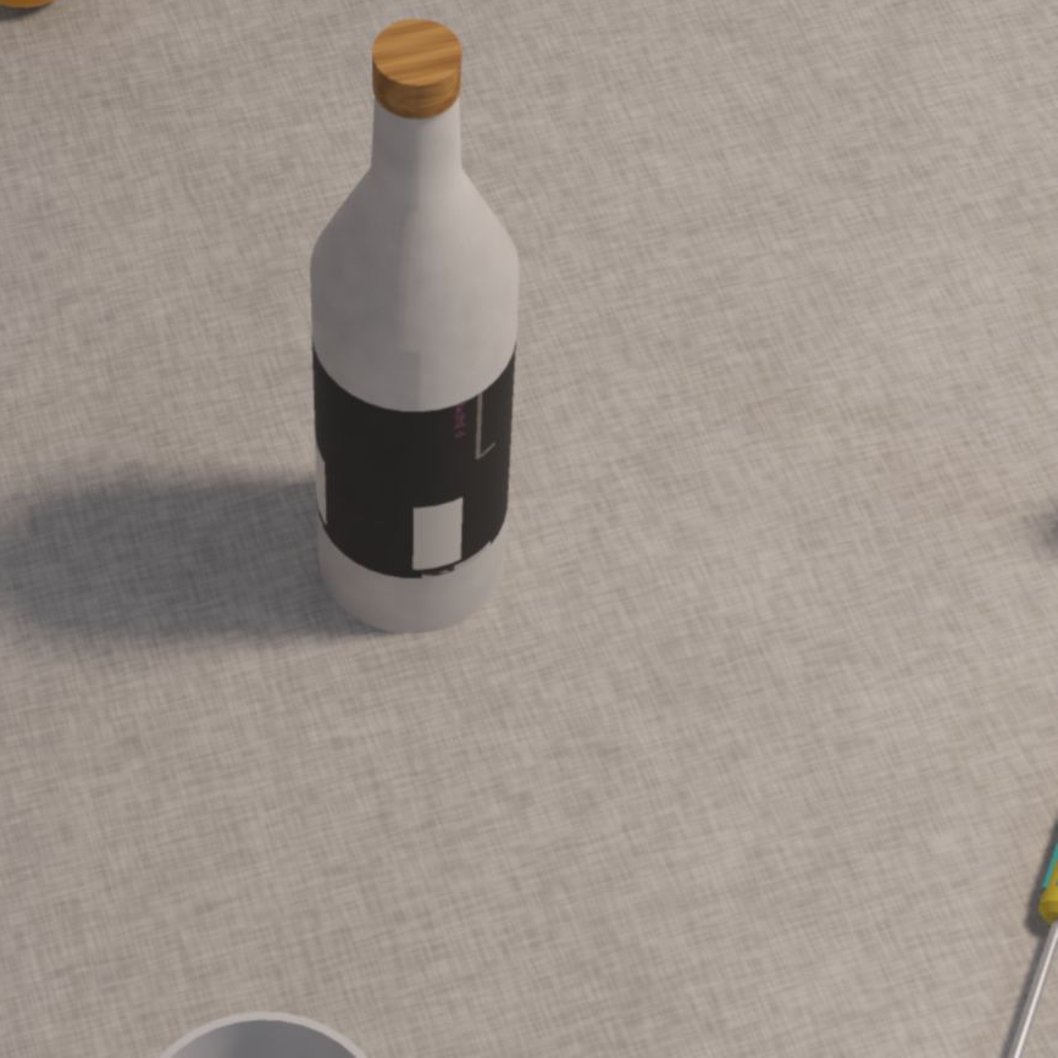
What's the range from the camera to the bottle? 1179 mm
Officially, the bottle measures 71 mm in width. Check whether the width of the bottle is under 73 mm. Yes
